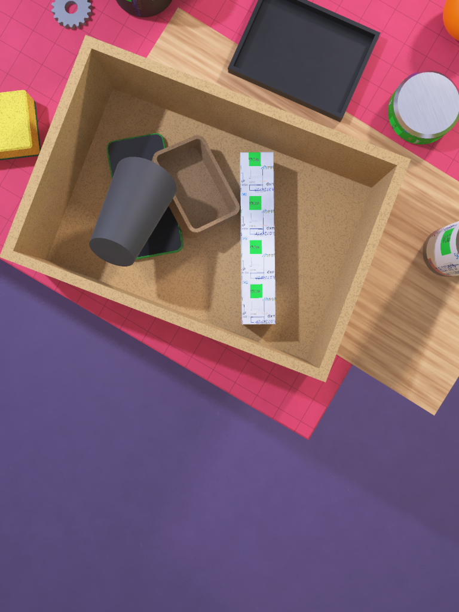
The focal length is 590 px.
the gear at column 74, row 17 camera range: 76.1 centimeters
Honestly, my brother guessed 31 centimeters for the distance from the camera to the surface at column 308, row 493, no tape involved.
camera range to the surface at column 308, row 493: 150.7 centimeters
